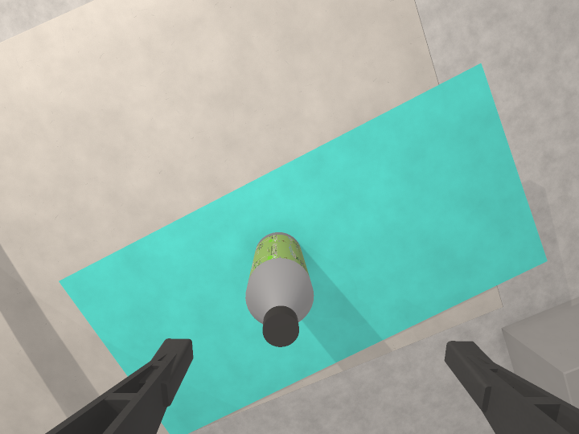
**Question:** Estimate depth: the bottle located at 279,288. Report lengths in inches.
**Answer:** Around 10.2 in.

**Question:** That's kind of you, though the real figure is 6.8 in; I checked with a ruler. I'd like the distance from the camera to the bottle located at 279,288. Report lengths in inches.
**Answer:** 6.8 in.

